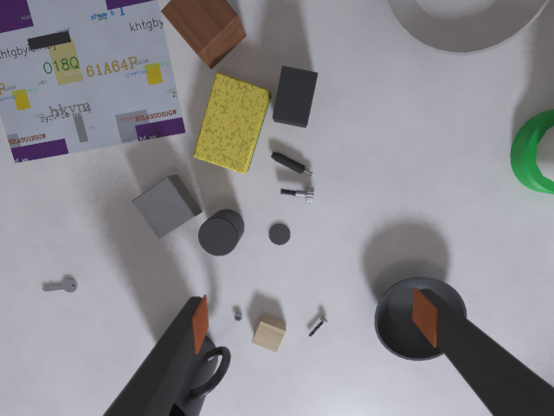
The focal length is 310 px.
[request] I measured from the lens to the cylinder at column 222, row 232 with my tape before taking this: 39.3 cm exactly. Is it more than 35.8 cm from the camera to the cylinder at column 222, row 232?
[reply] yep
